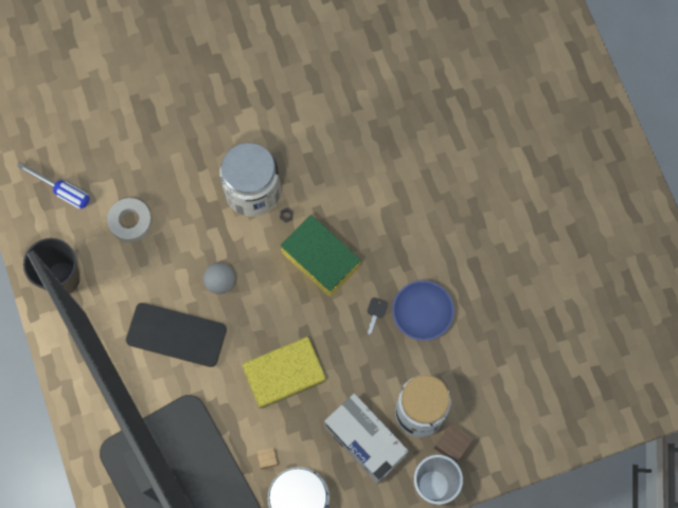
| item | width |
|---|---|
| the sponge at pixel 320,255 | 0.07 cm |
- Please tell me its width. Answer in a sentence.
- I think there's been a mix-up: it looks like 0.07 metres, not 0.07 cm.
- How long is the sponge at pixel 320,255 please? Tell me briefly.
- Roughly 0.11 metres at its longest.
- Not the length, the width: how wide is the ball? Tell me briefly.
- About 0.05 metres.
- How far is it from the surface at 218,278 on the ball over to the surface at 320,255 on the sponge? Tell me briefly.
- roughly 0.16 metres
